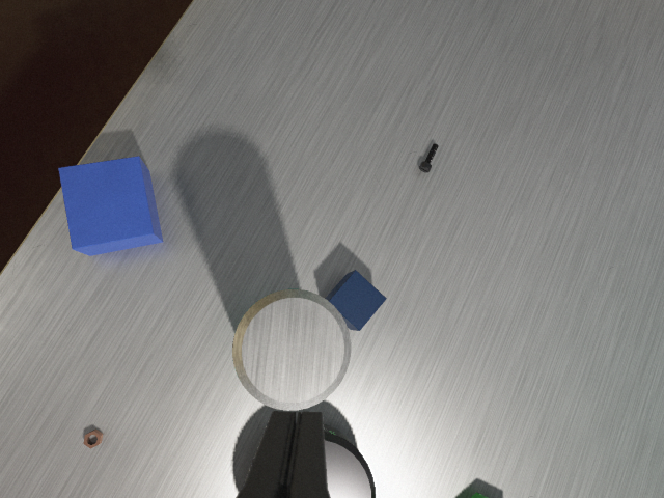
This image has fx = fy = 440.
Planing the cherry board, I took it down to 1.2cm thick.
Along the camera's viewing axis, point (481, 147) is 37.6cm out.
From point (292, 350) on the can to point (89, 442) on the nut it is 19cm.
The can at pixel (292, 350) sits 19cm from the camera.
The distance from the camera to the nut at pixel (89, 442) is 28.6cm.
